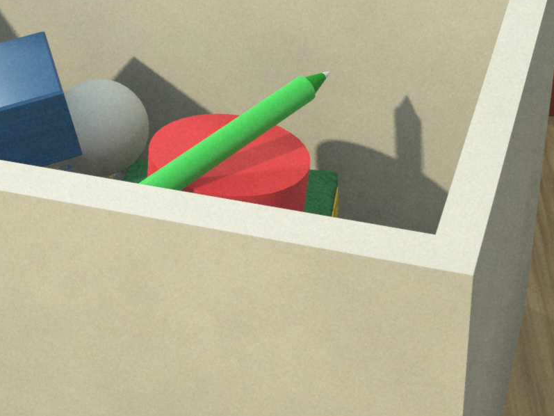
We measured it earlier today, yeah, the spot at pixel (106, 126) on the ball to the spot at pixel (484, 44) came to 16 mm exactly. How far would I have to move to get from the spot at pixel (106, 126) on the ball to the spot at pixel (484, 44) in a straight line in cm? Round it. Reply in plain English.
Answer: I think there's been a mix-up: it looks like 16 cm, not 16 mm.
